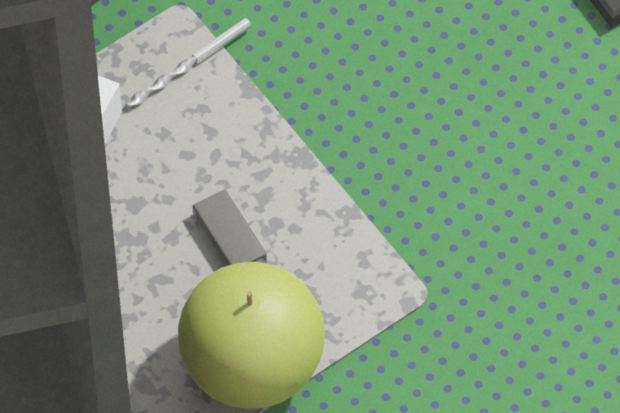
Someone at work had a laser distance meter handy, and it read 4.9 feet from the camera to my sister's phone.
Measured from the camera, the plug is 7.4 feet away.
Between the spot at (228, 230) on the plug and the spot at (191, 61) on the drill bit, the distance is 0.3 feet.
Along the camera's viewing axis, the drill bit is 7.6 feet out.
